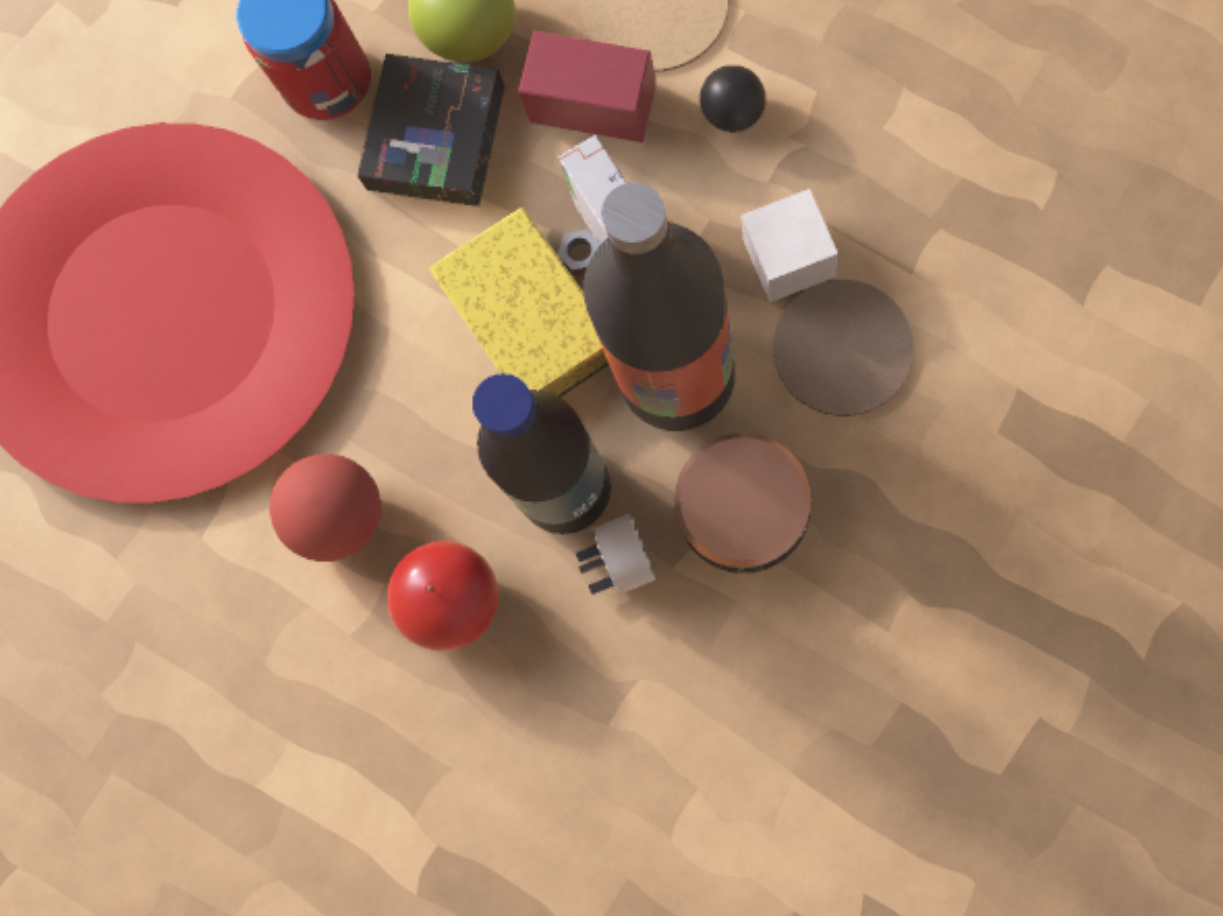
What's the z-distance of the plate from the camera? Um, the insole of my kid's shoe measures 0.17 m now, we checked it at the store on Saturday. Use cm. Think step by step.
Real span ≈ 25.7 cm
Edges: (11, 455), (297, 169)
Span in the image = sqrt((297 - 11)^2 + (455 - 169)^2) = 404 px
Focal length ≈ 1620 px
Distance from the camera = focal length * real span / span in the image = 1620 * 25.7 / 404 = 103.1 cm
